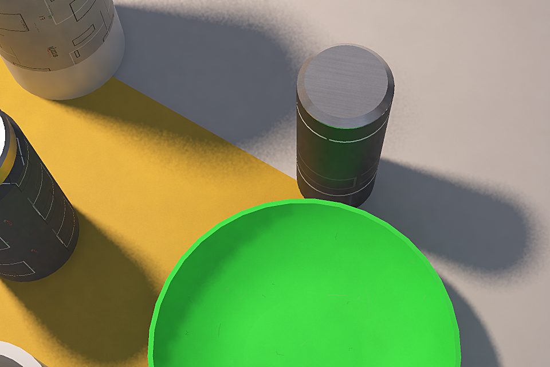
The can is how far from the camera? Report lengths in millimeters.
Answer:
439 millimeters
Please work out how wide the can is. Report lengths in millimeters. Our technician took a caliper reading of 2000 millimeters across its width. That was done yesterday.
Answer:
That 2000 millimeters doesn't fit this picture. I'd estimate 51 millimeters.
